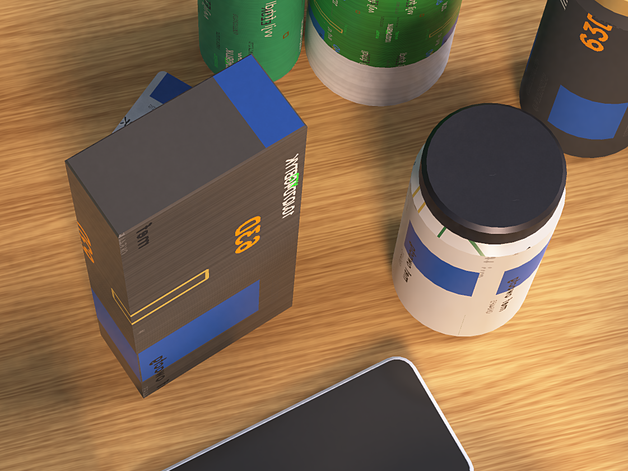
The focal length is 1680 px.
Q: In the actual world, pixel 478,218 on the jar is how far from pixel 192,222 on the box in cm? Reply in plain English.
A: About 12.7 centimeters apart.
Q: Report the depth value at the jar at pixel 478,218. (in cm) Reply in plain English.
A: It's roughly 70.2 centimeters from the lens.
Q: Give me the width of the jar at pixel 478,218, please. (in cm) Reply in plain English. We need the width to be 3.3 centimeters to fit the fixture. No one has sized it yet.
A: Around 6.4 centimeters, I'd say.
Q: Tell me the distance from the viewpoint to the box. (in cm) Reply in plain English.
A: 65.4 centimeters from the camera.
